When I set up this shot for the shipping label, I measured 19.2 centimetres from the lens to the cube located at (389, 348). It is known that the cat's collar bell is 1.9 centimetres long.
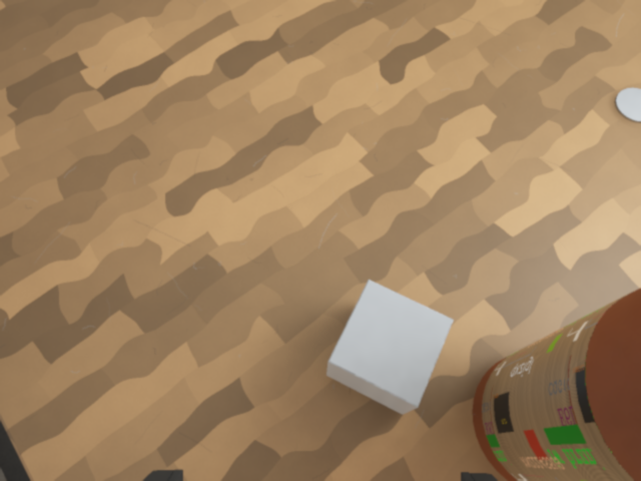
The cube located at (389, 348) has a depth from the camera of 19.2 centimetres.
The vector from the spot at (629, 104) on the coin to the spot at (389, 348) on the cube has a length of 20.3 centimetres.
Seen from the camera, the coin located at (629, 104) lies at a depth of 27.9 centimetres.
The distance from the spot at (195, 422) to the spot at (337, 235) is 10.5 centimetres.
